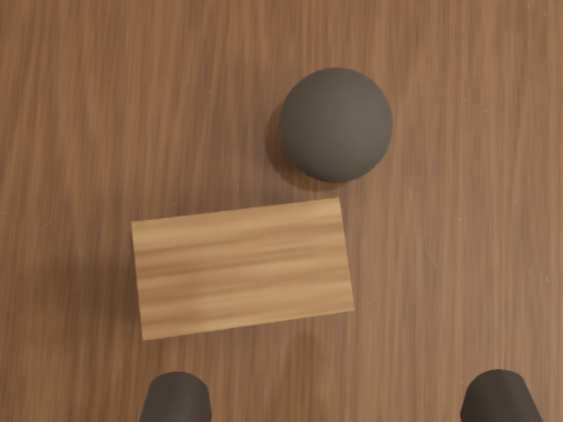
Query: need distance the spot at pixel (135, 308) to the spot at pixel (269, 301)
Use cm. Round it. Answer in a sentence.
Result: The distance is about 8 centimetres.
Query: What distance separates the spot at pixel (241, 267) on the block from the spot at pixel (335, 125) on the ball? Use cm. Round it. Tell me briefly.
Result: Estimated: 8 centimetres.
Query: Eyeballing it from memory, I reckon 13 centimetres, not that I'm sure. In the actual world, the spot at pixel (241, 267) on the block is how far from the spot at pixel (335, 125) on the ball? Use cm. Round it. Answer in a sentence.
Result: My estimate is 8 centimetres.
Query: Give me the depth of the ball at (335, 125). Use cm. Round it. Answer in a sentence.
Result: The depth is 22 centimetres.
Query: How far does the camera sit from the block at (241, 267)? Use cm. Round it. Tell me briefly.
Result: Estimated at 22 centimetres.
